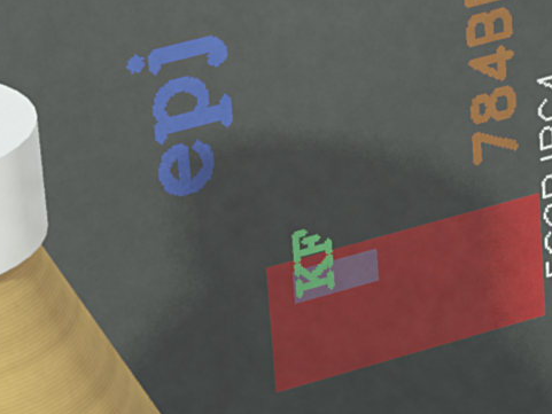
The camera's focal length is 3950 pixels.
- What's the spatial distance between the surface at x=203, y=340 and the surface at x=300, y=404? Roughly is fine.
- 2 centimeters
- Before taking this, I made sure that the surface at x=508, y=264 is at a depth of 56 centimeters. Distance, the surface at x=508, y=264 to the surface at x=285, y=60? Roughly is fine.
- 5 centimeters
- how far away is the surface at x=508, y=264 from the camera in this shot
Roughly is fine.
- 56 centimeters
